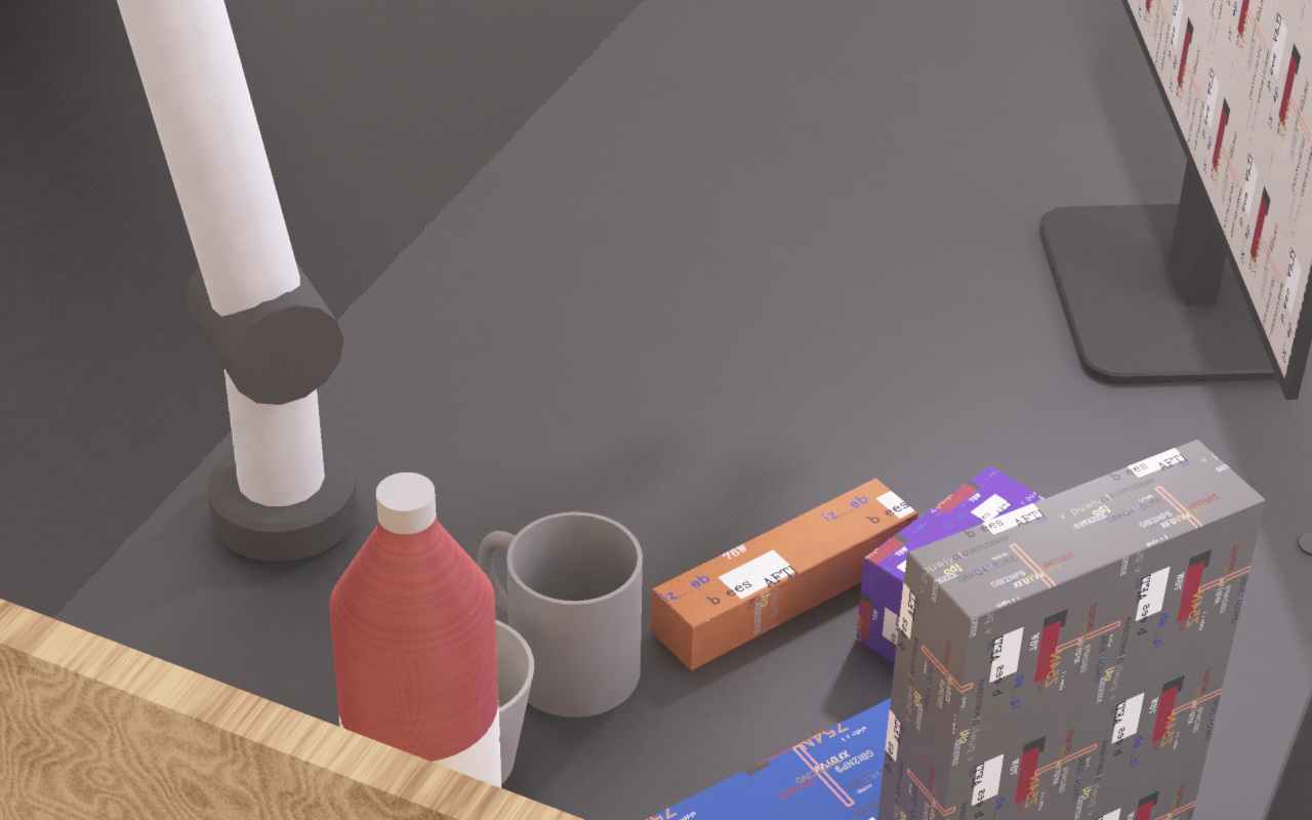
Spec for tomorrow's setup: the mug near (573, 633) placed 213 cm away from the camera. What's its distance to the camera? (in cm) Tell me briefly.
Looks like 153 cm.
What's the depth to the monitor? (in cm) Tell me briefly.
I'd estimate 173 cm.
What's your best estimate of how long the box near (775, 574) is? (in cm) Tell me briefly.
It's 20 cm long.
